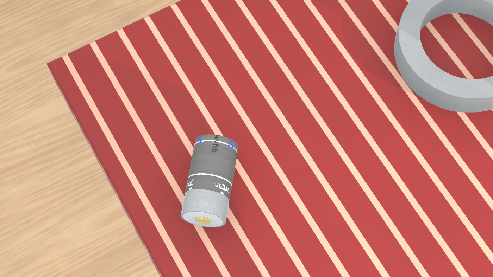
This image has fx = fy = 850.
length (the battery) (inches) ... 2.7
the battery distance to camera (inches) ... 24
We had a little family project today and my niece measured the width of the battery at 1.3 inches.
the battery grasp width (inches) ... 1.3
